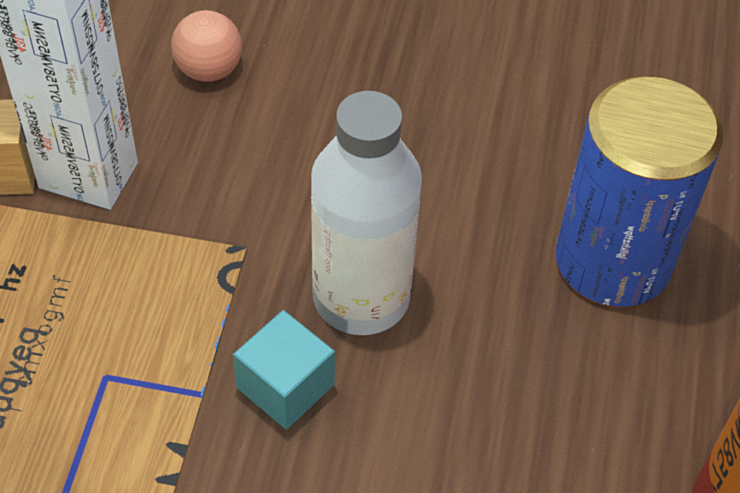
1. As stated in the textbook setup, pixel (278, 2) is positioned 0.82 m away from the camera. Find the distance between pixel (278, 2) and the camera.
0.82 m
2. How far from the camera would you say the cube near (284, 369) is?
~0.629 m
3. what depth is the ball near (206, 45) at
~0.748 m
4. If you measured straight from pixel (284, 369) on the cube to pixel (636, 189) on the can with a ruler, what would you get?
~0.186 m
